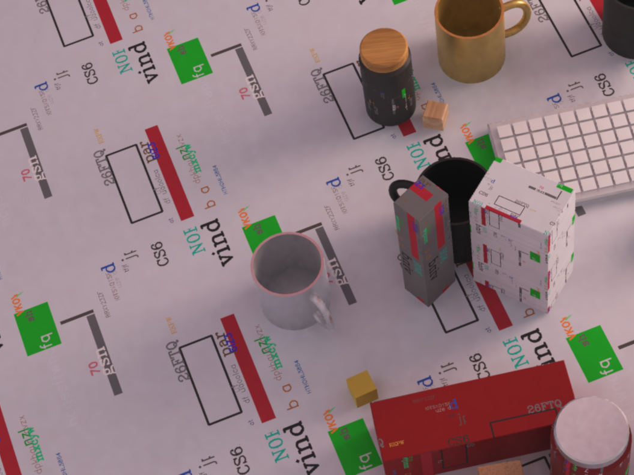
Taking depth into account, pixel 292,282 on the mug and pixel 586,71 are 1.5 feet apart.
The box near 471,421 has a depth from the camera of 6.3 feet.
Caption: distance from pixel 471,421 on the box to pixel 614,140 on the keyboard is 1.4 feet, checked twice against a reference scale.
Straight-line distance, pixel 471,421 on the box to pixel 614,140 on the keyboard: 1.4 feet.
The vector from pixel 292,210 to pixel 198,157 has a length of 0.5 feet.
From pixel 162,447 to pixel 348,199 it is 1.3 feet.
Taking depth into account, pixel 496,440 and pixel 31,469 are 1.7 feet apart.
